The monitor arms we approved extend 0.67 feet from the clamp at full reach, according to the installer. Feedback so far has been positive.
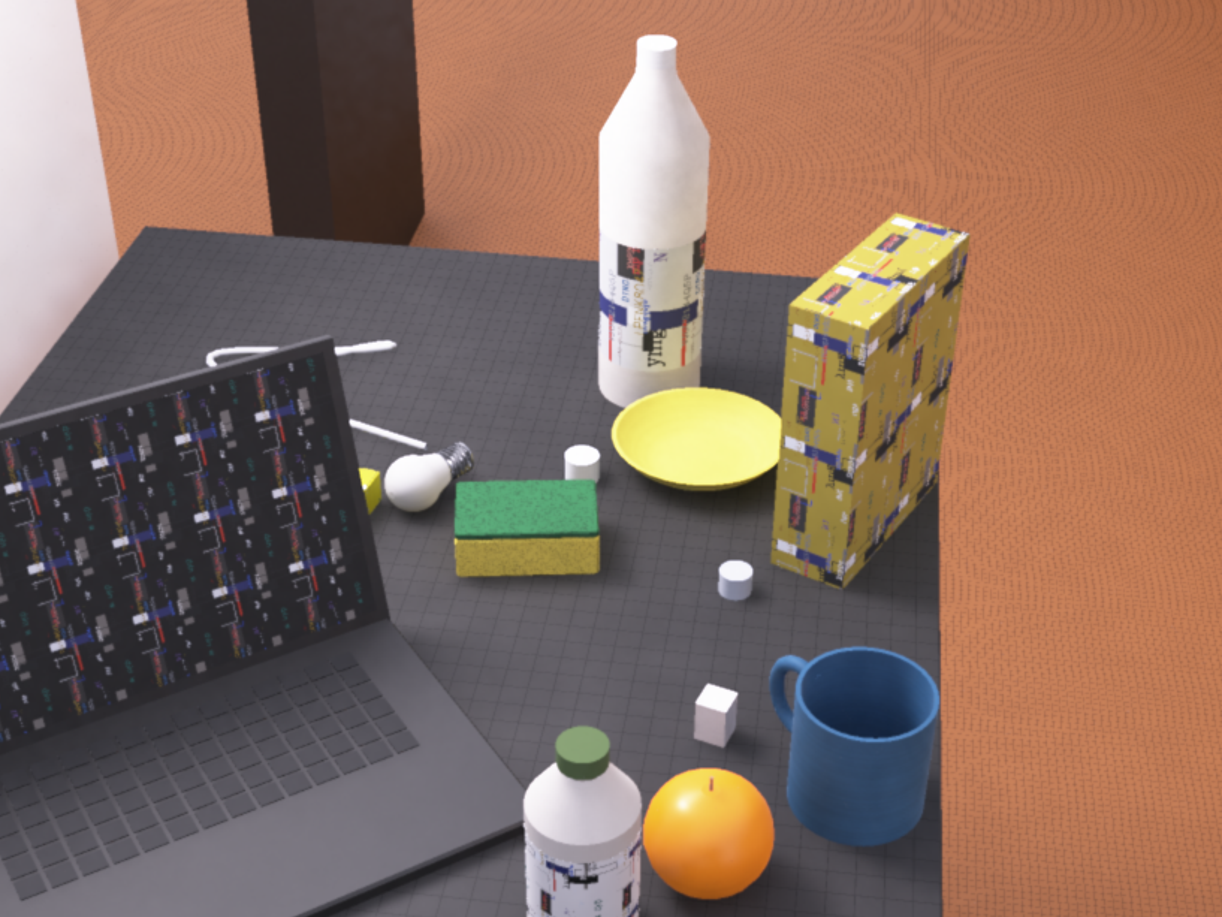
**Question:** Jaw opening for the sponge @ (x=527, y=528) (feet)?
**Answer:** 0.3 feet.

